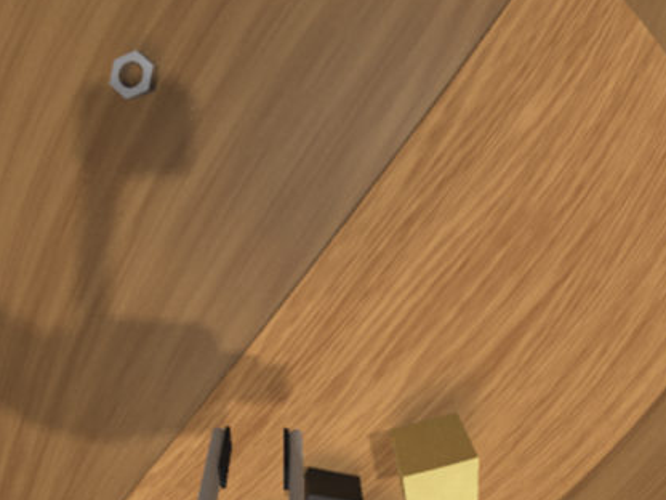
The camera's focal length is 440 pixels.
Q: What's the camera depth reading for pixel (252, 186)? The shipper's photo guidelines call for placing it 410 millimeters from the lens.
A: approximately 163 millimeters
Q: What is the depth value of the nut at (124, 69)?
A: approximately 142 millimeters
